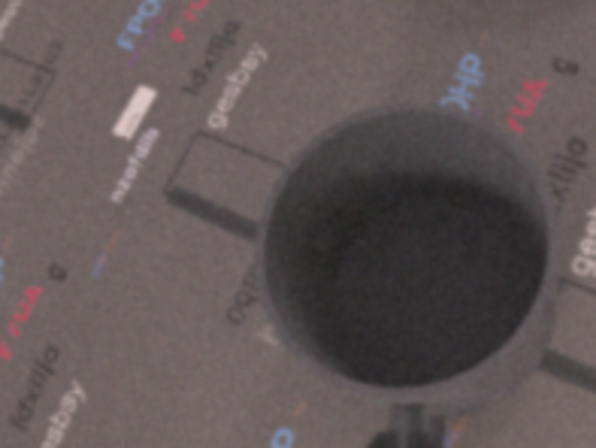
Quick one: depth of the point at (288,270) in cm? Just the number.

24

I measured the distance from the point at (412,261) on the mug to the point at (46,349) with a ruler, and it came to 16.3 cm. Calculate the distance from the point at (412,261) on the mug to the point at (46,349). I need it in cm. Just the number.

16.3

